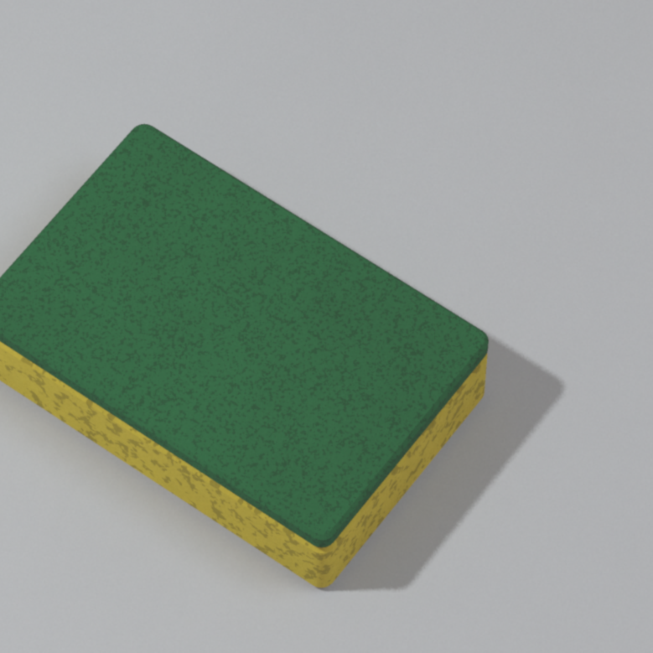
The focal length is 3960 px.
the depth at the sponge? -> 0.99 m
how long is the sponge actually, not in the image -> 0.114 m
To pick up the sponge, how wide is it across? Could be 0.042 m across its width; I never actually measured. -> 0.077 m
